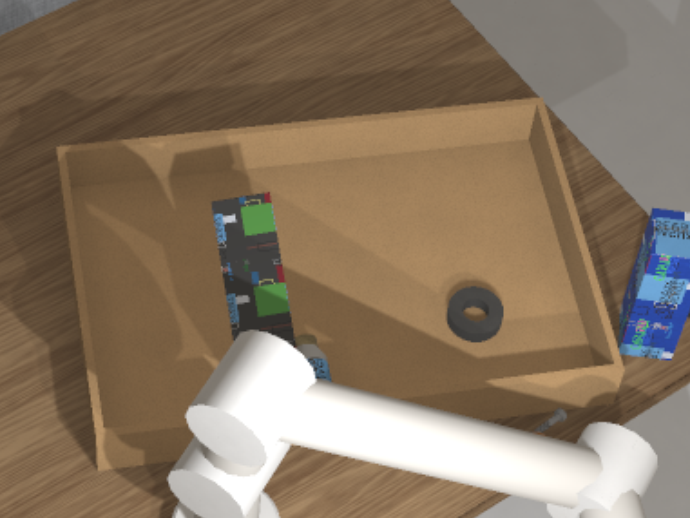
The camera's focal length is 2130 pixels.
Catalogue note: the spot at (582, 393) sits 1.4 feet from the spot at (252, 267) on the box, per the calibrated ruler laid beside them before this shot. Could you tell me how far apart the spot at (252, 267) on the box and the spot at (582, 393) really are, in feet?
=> 1.4 feet
